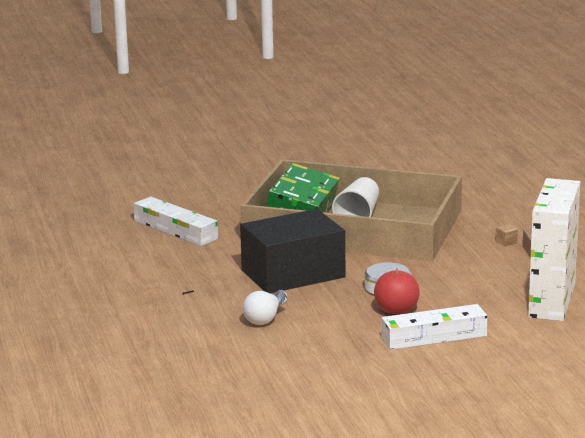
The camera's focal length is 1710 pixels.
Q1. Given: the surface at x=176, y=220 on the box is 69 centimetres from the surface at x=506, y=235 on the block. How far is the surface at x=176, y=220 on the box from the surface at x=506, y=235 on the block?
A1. A string stretched from the surface at x=176, y=220 on the box to the surface at x=506, y=235 on the block would measure 69 centimetres.

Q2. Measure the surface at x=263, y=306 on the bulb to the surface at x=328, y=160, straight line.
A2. The distance from the surface at x=263, y=306 on the bulb to the surface at x=328, y=160 is 90 centimetres.

